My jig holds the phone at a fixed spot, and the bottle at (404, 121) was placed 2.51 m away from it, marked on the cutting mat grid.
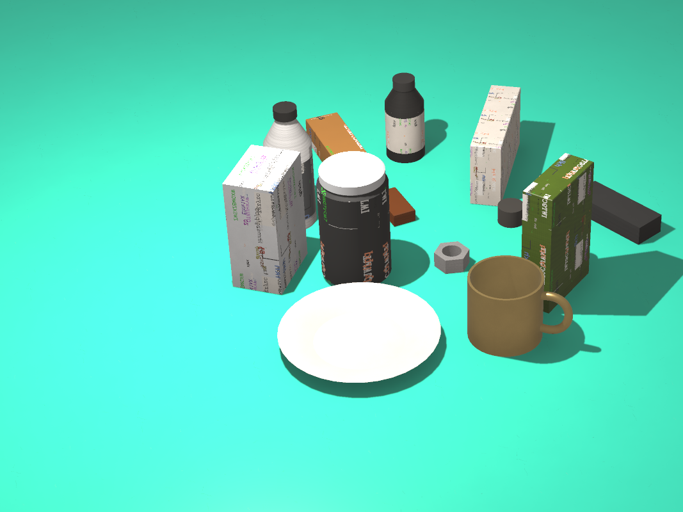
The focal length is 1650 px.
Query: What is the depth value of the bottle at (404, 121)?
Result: 2.51 m
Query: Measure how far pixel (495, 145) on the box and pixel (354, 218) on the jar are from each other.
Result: roughly 0.29 m
